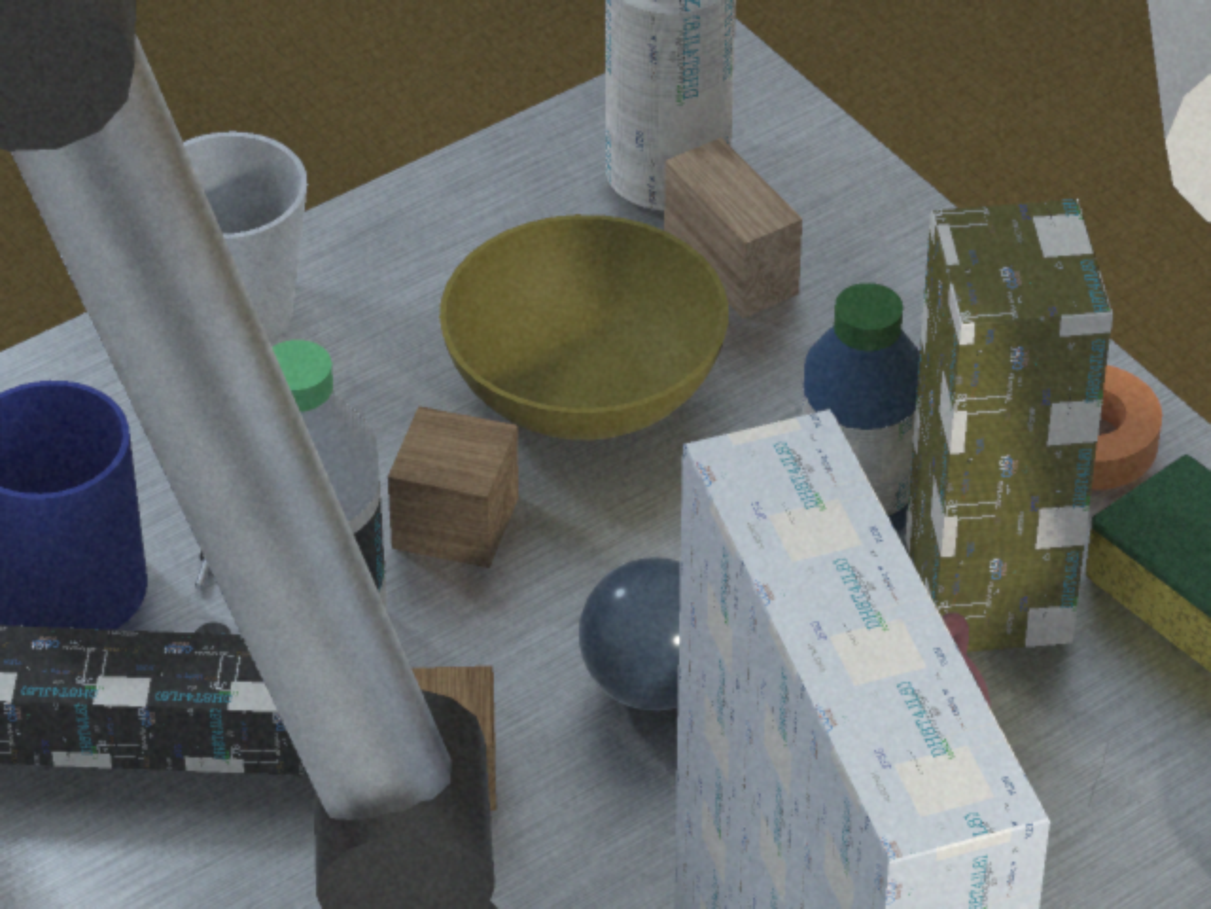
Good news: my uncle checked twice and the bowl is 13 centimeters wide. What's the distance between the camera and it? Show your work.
True size ≈ 13.0 cm (given)
Edge pixels: (441, 327), (725, 327)
Apparent size = 725 − 441 = 284 px
Focal length ≈ 3960 px
Depth = focal length × true size / apparent size = 3960 × 13.0 / 284 = 181.3 cm
